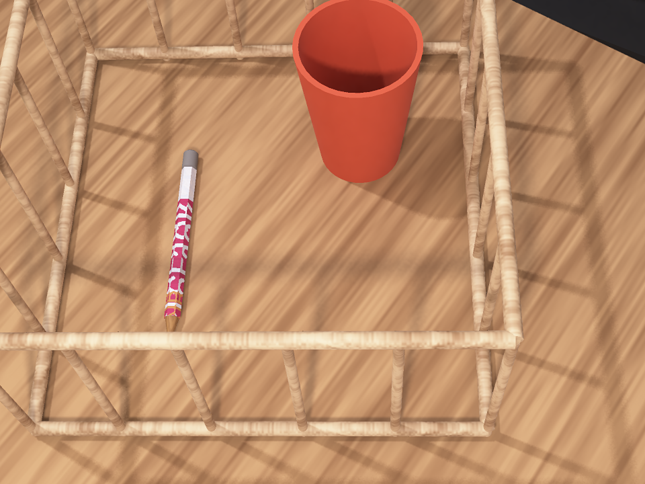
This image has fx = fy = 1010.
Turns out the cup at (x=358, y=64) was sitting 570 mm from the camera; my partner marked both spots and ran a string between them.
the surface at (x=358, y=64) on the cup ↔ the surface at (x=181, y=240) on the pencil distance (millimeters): 140
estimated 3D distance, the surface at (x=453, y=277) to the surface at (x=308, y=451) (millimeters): 125
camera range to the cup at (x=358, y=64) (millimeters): 570
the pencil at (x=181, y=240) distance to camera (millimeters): 567
